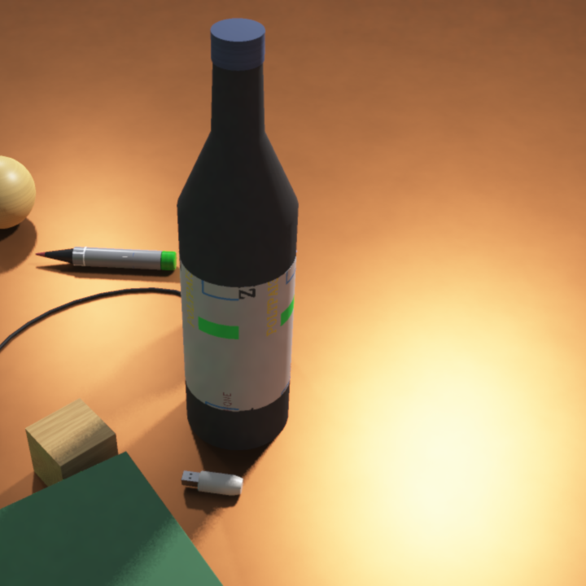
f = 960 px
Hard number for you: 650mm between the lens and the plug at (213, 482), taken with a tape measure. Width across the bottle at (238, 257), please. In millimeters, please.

Approximately 72mm

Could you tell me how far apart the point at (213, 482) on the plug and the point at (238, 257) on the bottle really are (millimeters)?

Approximately 166mm

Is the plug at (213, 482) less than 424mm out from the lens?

No

